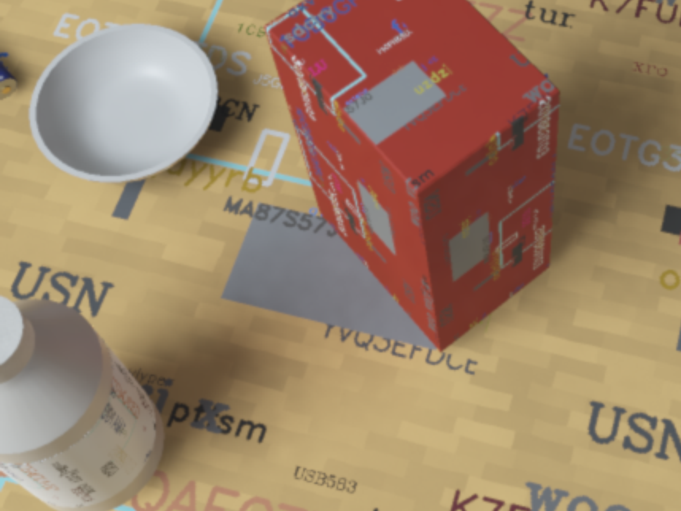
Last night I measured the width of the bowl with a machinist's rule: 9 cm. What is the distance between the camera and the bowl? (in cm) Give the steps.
Actual size: about 9.0 cm (your figure)
Endpoints: (30, 103), (215, 103)
Apparent size = 215 - 30 = 185 px
Focal length: about 1250 px
Distance = focal length * actual size / apparent size = 1250 * 9.0 / 185 = 60.8 cm
